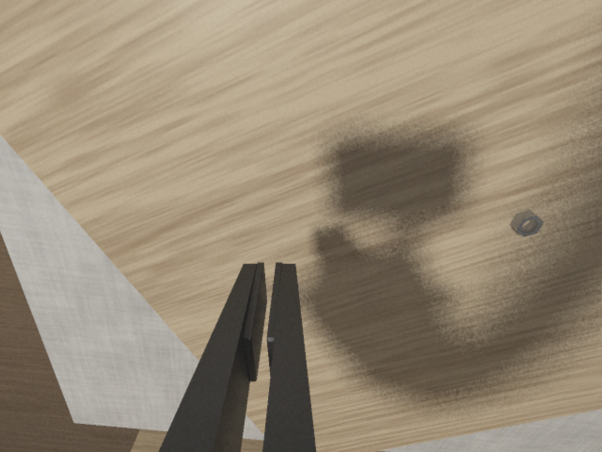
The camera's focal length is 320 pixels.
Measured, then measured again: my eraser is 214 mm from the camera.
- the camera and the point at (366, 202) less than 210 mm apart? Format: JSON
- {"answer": true}
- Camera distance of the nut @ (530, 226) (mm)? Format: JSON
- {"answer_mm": 184}
